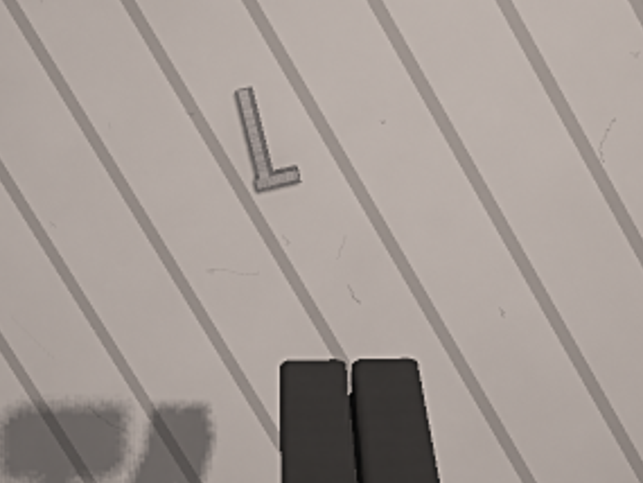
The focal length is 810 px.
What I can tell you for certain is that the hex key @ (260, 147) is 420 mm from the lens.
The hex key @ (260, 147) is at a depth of 420 mm.
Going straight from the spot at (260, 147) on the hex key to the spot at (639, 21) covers 199 mm.
